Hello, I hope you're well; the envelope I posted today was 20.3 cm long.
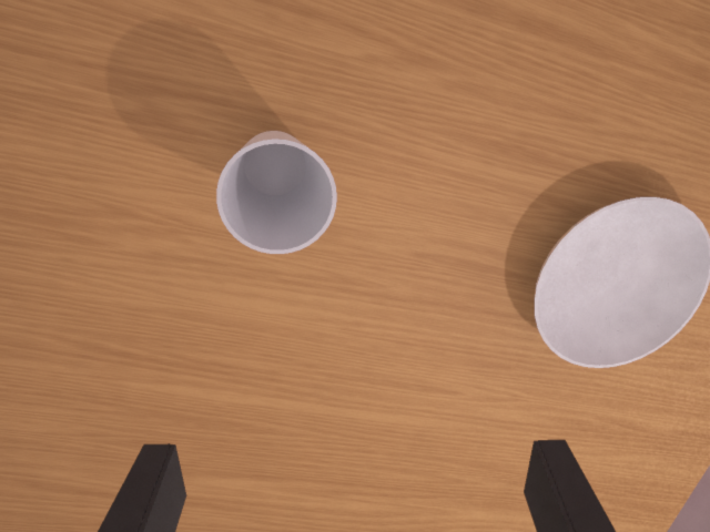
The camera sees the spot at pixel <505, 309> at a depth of 57.1 cm.
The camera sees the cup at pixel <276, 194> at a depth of 48.2 cm.
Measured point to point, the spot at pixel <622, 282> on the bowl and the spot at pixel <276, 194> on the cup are 36.6 cm apart.
